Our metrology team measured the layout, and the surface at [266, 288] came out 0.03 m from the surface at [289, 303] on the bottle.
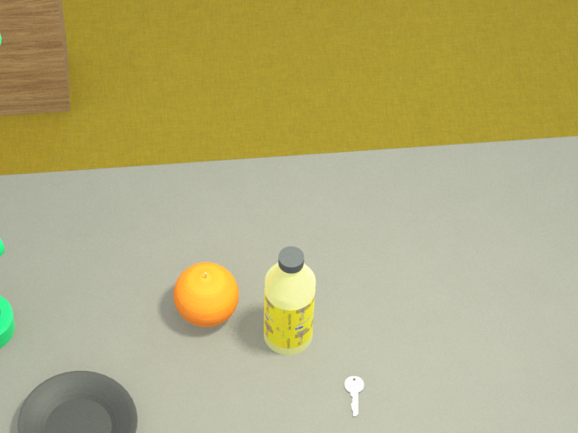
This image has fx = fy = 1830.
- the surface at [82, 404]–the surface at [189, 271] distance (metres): 0.18
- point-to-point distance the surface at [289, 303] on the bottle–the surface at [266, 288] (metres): 0.03
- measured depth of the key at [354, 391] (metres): 1.94
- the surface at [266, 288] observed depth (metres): 1.9
